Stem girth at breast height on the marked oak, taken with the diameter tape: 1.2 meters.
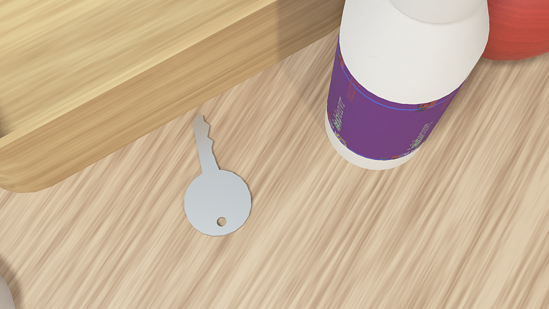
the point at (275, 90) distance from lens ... 0.298 meters
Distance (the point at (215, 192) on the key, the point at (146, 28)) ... 0.082 meters
